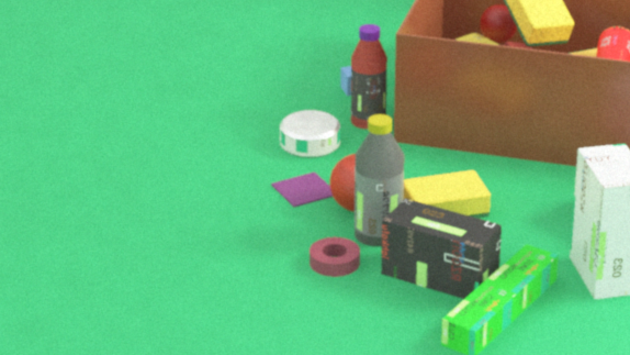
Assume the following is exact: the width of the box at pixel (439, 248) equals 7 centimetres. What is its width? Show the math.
Actual size = 7.0 cm, as given
So the width is 7.0 cm.
